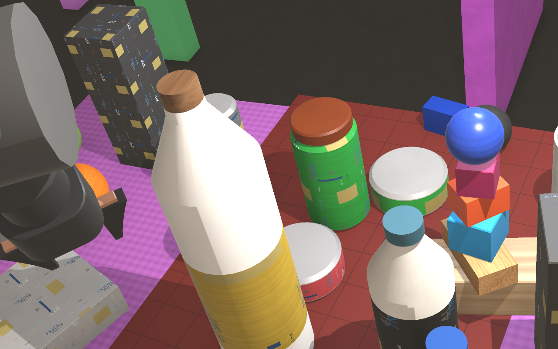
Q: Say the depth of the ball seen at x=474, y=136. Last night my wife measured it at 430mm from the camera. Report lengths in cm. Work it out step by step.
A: Depth = 43.0 cm, as given
So the depth is 43.0 cm.
